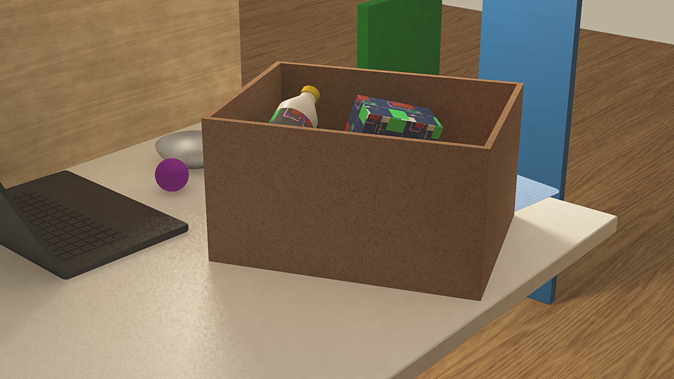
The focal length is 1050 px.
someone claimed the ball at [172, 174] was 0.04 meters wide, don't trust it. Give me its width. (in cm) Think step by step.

Distance ~ 174.4 cm
Endpoints: (157, 167), (186, 182)
Size in pixels = sqrt((186 - 157)**2 + (182 - 167)**2) = 33 px
Actual size = distance * size in pixels / focal length = 174.4 * 33 / 1050 = 5.5 cm
